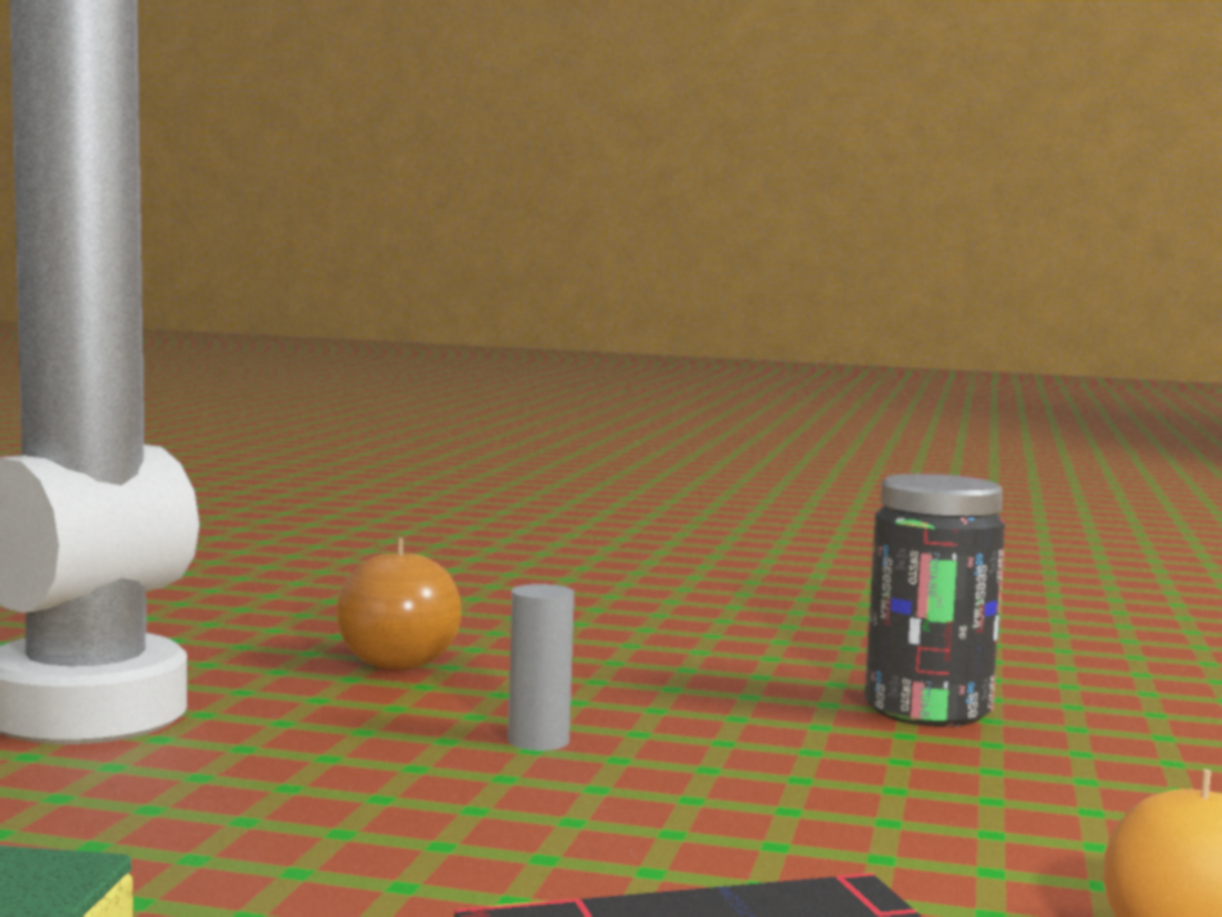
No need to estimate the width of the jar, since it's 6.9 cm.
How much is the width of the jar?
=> 6.9 cm
